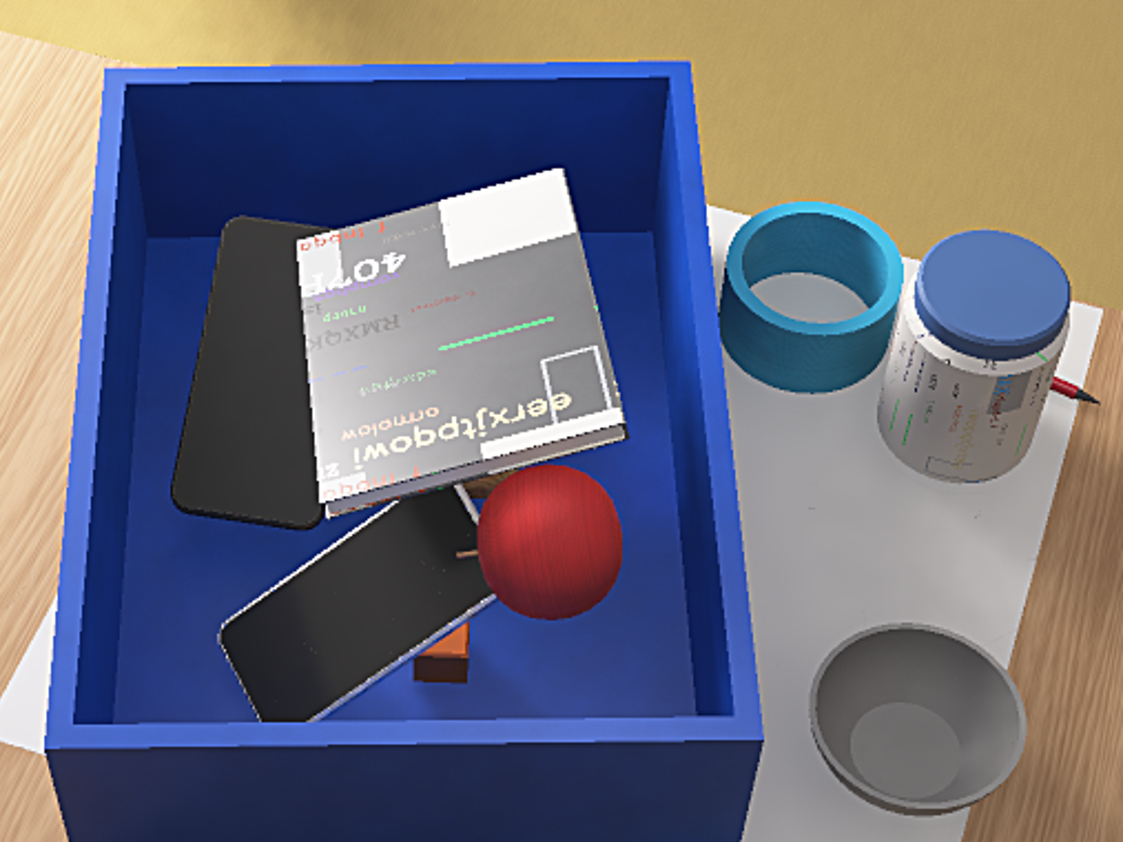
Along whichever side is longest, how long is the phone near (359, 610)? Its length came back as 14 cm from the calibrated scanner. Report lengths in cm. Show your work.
Real size ≈ 14.0 cm (as stated)
There's nothing to calculate: the length is 14.0 cm.
